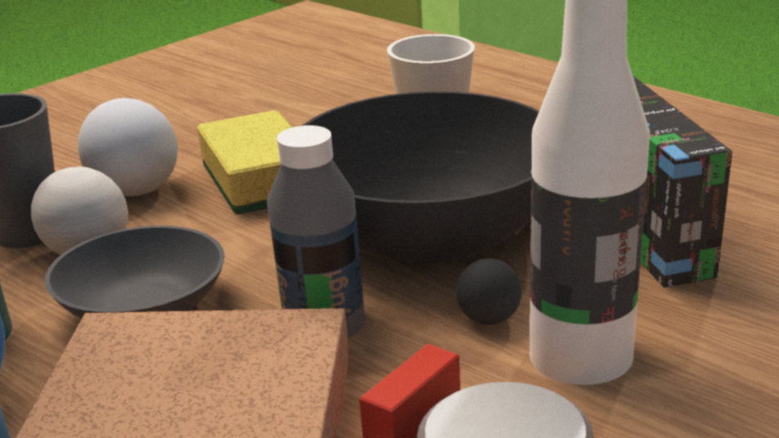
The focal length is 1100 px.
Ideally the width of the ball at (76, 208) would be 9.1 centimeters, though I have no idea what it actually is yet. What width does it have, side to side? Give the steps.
Depth ~ 72.7 cm
Opposite edges: (33, 223), (119, 188)
Size in the image = sqrt((119 - 33)**2 + (223 - 188)**2) = 93 px
Actual size = depth * size in the image / focal length = 72.7 * 93 / 1100 = 6.1 cm
